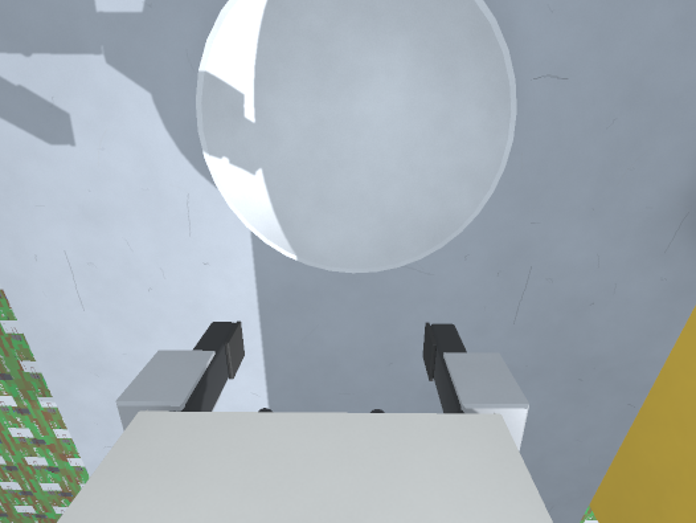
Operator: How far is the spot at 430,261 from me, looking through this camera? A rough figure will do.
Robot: It's 28 cm away.
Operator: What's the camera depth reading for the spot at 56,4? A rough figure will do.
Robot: The camera is 22 cm from the spot at 56,4.
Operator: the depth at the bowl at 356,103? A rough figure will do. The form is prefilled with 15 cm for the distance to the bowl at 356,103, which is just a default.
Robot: About 23 cm from the camera.
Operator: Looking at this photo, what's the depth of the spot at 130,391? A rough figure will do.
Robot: Roughly 13 cm.
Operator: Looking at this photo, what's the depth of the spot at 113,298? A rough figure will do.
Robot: The spot at 113,298 sits about 31 cm away.
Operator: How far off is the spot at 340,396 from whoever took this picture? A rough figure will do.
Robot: Somewhere near 35 cm.
